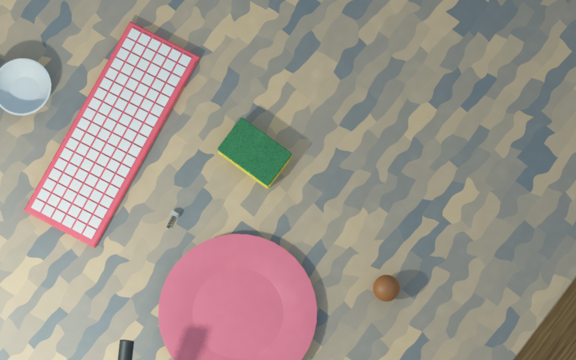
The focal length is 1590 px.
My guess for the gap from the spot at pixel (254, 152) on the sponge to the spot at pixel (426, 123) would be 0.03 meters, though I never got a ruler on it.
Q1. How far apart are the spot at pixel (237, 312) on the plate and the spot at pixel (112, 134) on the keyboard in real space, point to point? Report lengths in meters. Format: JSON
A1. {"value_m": 0.35}

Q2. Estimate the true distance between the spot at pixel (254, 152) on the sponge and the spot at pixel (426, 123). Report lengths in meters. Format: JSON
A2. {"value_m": 0.29}

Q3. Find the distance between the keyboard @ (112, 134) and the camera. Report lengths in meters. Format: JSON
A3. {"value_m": 2.58}

